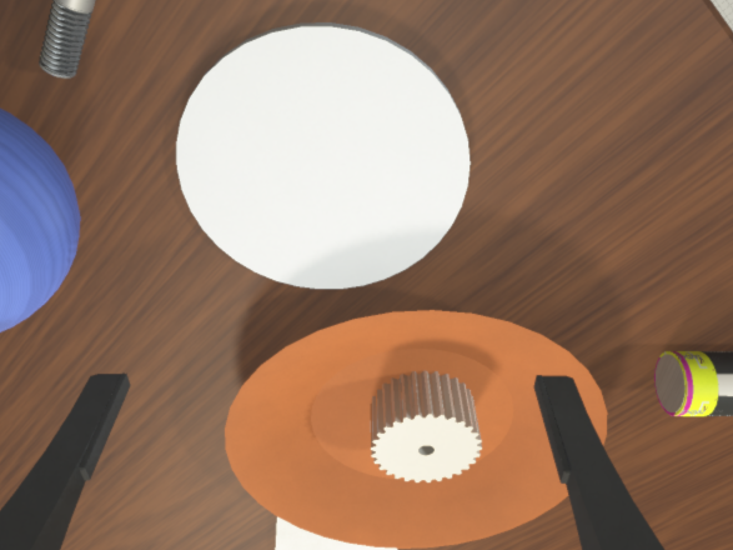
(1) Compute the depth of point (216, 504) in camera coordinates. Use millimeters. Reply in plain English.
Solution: In camera coordinates, point (216, 504) has a depth of 324 millimetres.
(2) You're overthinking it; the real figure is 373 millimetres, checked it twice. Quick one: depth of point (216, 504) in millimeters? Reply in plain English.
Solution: The scene depth at point (216, 504) is 373 millimetres.
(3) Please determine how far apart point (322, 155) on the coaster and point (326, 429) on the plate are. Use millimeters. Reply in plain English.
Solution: Going straight from point (322, 155) on the coaster to point (326, 429) on the plate covers 159 millimetres.
